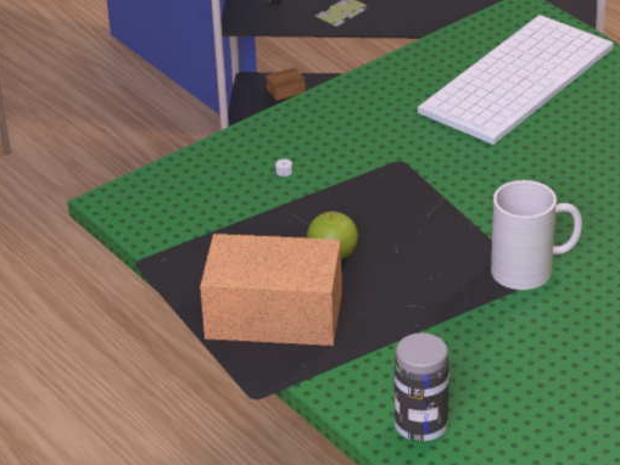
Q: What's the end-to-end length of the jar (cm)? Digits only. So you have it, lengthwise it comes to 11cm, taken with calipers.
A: 11
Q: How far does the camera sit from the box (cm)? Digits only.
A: 205
